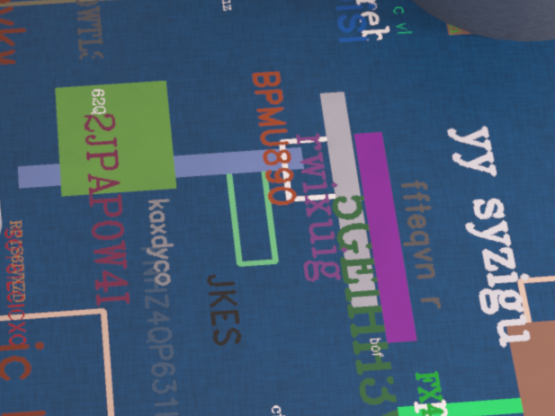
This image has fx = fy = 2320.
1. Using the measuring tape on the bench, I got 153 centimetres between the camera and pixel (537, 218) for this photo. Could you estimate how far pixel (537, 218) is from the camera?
153 centimetres
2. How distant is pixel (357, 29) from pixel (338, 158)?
about 12 centimetres
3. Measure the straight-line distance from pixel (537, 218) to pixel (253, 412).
about 24 centimetres
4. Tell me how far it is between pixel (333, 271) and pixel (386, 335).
about 6 centimetres
